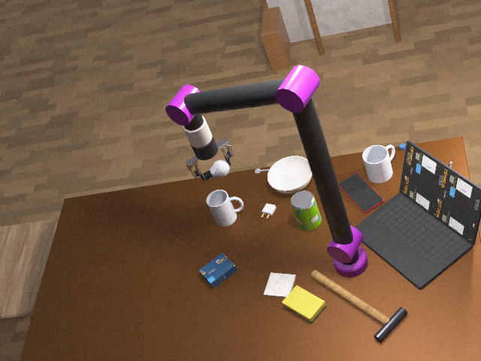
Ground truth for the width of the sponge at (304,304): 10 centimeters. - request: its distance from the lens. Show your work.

True size ≈ 10.0 cm (given)
Edge pixels: (297, 314), (310, 293)
Apparent size = √((310 - 297)² + (314 - 293)²) = 25 px
Focal length ≈ 810 px
Depth = focal length × true size / apparent size = 810 × 10.0 / 25 = 324.0 cm
